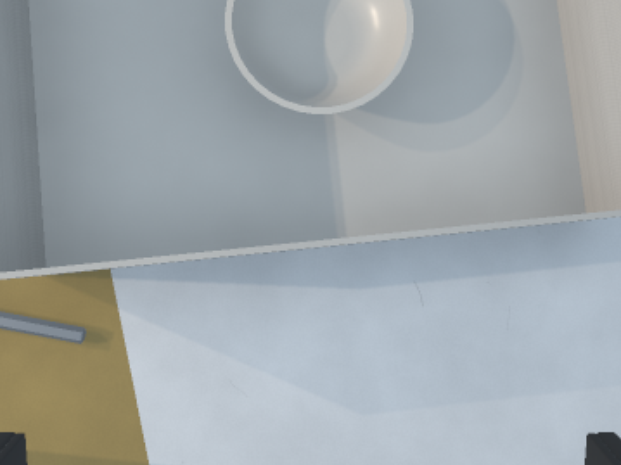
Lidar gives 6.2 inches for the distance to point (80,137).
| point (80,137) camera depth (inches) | 6.2 |
